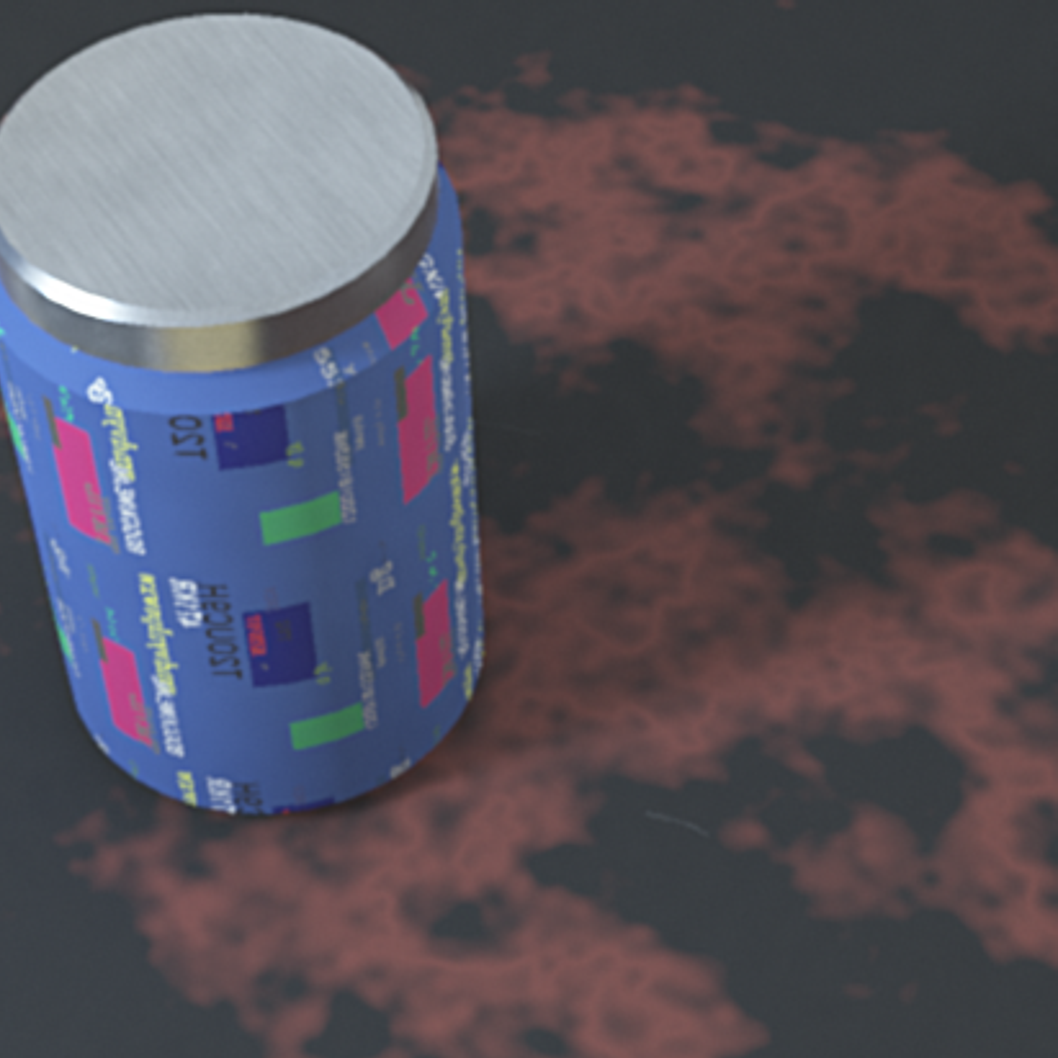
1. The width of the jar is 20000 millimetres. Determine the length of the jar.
About 161 millimetres.
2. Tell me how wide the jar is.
20000 millimetres can't be right. It looks like about 86 millimetres.
